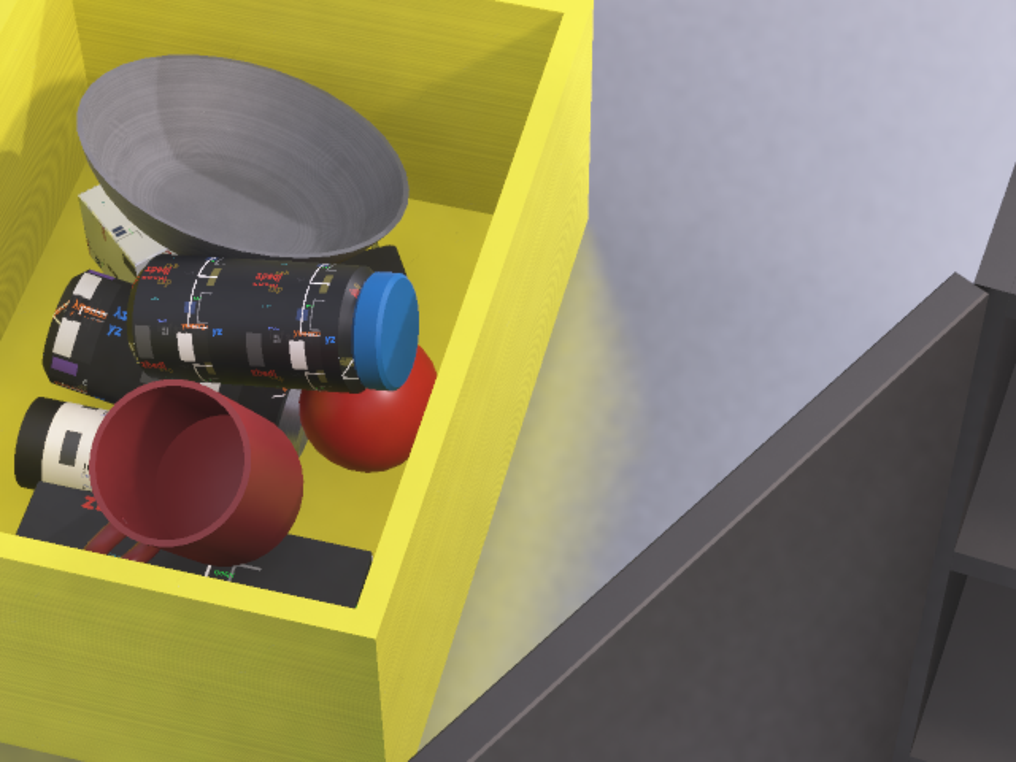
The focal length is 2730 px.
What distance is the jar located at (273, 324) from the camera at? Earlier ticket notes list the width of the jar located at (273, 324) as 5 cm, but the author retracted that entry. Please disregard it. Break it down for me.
Actual size ≈ 6.0 cm
Opposite edges: (269, 386), (276, 261)
Size in the image = √((276 − 269)² + (386 − 261)²) = 125 px
Depth = focal length × actual size / size in the image = 2730 × 6.0 / 125 = 131.0 cm
